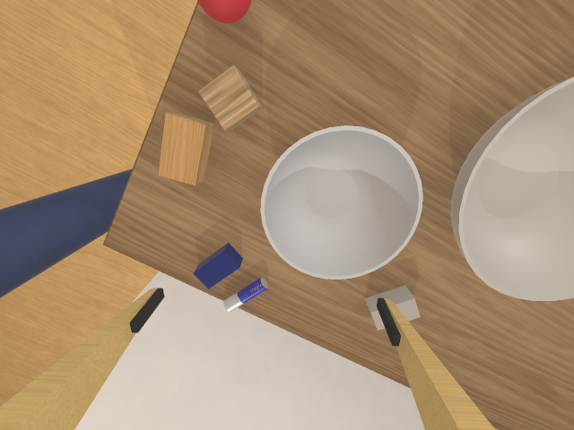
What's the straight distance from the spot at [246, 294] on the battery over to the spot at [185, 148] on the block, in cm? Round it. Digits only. 15
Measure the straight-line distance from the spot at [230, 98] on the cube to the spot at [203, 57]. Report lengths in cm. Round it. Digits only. 5
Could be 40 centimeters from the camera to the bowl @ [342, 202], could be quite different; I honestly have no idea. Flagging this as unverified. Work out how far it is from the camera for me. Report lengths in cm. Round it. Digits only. 25
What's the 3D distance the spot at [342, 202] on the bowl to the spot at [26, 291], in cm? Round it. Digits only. 163
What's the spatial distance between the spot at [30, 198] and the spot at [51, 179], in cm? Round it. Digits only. 13
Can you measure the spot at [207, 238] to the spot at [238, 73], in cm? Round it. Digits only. 15
